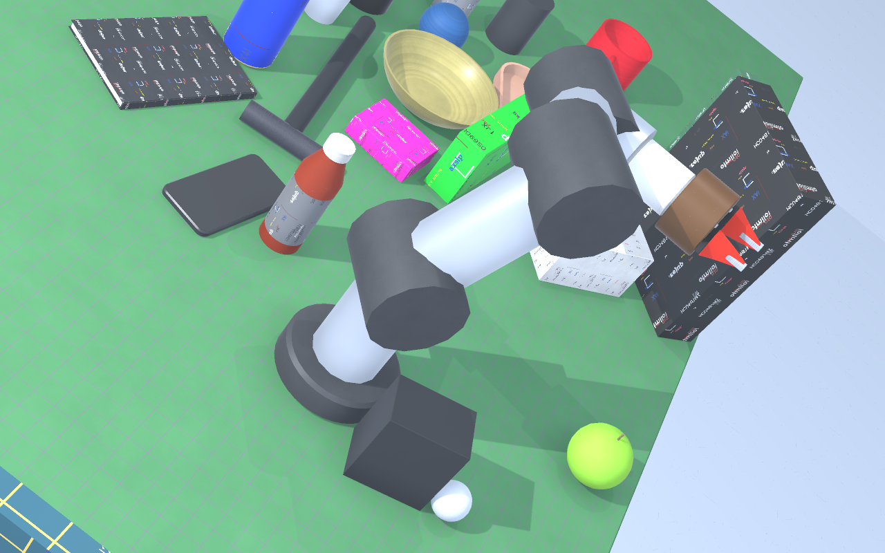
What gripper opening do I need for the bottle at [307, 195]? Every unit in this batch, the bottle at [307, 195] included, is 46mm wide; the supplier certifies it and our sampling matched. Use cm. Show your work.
Physical span: about 4.6 cm, as given
No estimate is needed, so the answer is 4.6 cm.
